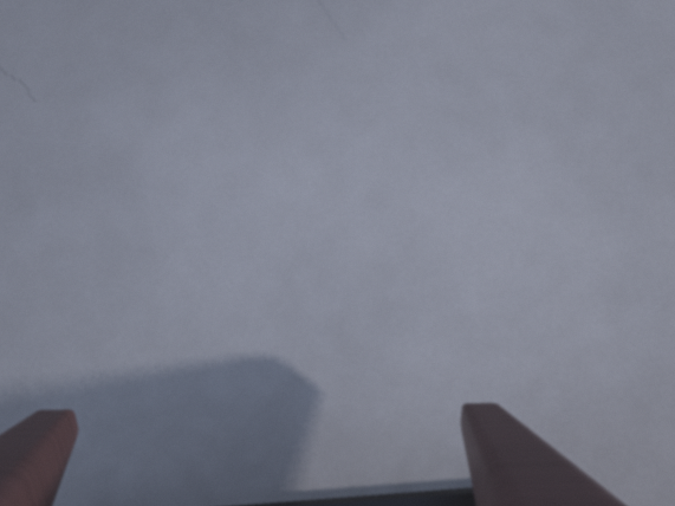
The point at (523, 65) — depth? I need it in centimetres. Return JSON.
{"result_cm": 15.3}

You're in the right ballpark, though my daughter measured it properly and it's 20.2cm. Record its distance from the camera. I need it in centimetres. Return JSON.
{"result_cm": 20.2}

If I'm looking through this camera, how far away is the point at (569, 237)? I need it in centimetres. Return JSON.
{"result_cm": 17.3}

